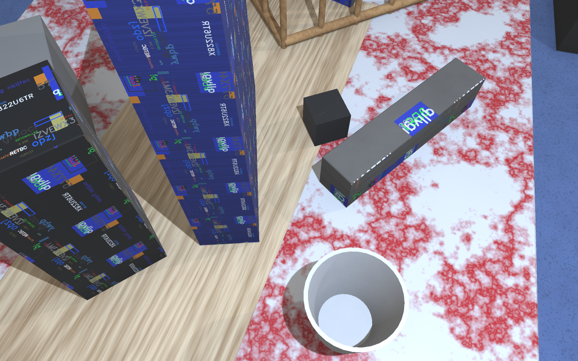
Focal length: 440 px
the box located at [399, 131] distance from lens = 41 centimeters
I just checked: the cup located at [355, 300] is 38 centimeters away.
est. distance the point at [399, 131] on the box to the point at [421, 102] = 4 centimeters
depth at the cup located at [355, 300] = 38 centimeters
